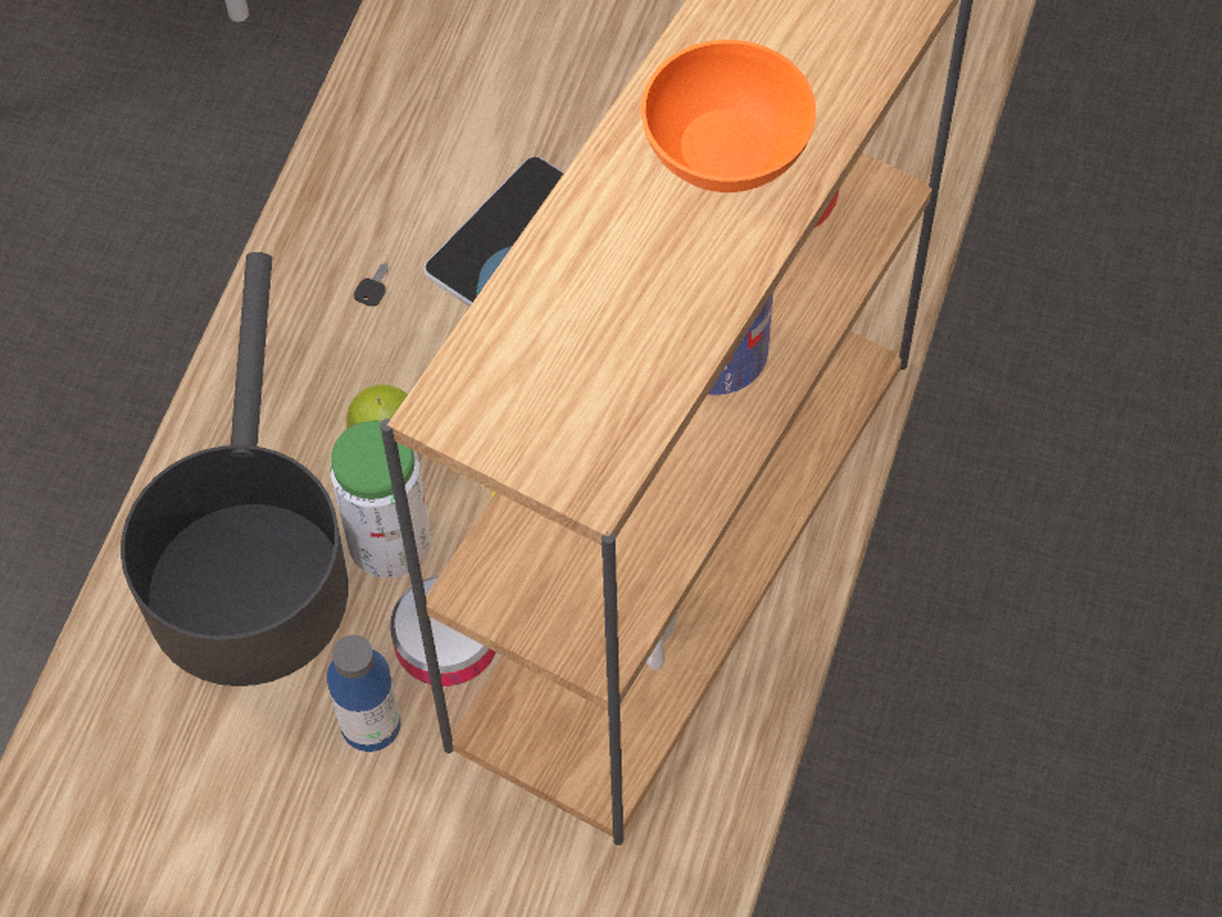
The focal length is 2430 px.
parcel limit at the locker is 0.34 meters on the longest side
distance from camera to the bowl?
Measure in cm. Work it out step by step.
Real size ≈ 10.8 cm
Endpoints: (642, 116), (814, 116)
Size in the image = 814 - 642 = 172 px
Depth = focal length · real size / size in the image = 2430 · 10.8 / 172 = 152.6 cm
